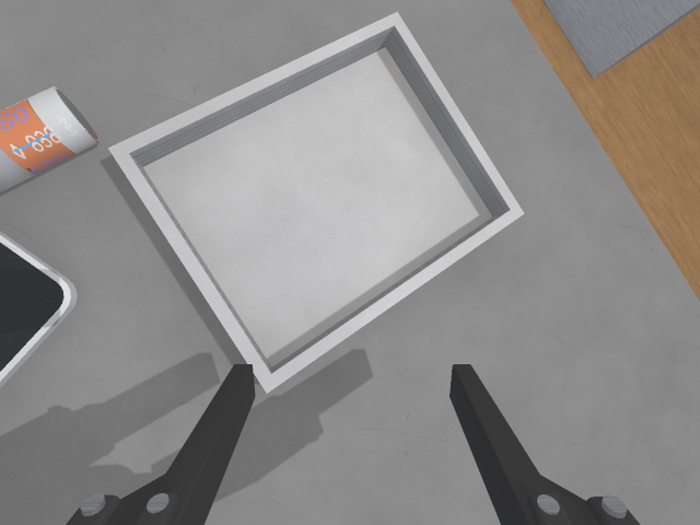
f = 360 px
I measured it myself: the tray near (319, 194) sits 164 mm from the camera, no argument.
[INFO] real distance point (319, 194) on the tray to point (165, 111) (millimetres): 77
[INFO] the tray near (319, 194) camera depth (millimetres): 164
